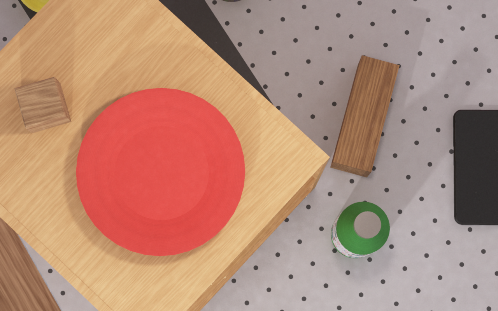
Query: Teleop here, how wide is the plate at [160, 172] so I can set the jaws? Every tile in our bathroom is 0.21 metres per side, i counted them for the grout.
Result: 0.17 metres
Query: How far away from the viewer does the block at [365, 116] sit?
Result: 1.53 metres
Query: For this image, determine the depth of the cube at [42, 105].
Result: 1.23 metres
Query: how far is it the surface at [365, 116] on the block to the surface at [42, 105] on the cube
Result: 0.46 metres
